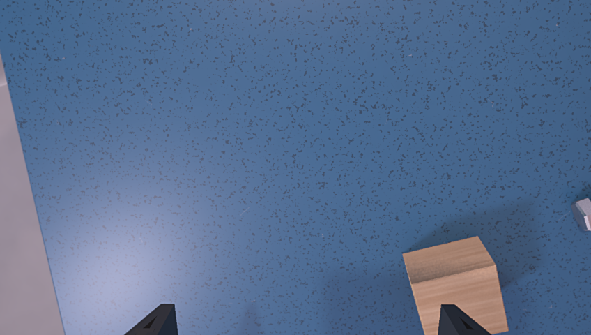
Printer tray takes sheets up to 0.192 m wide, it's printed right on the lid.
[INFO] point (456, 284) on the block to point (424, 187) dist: 0.052 m.
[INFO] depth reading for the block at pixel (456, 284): 0.237 m.
